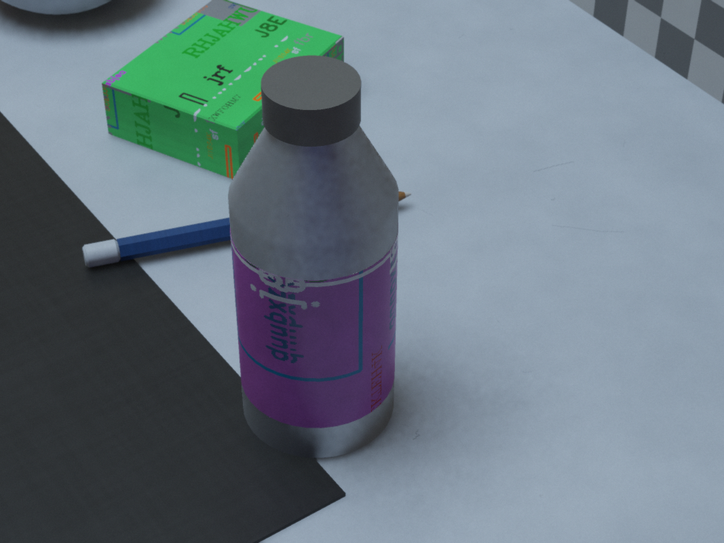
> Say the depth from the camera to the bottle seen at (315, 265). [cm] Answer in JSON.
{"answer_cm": 44}
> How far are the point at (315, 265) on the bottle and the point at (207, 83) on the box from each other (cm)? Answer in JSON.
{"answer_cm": 21}
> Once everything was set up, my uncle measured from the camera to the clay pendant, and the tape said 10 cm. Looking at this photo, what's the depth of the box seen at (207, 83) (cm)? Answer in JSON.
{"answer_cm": 63}
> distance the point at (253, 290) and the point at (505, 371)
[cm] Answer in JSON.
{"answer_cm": 12}
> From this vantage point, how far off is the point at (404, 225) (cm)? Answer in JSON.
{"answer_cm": 60}
